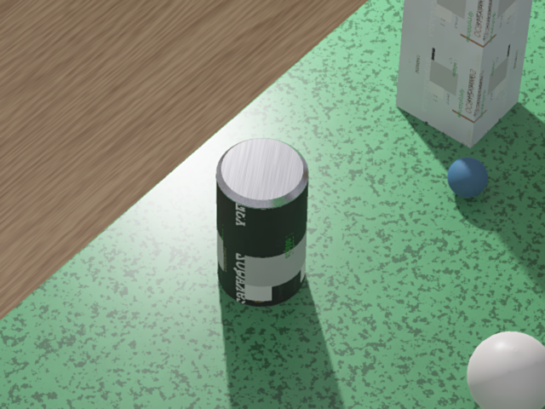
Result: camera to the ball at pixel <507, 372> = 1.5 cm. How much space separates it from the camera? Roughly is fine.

That 1.5 cm doesn't fit this picture. I'd estimate 1.5 m.

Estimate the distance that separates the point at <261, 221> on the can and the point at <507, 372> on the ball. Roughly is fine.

0.2 m.

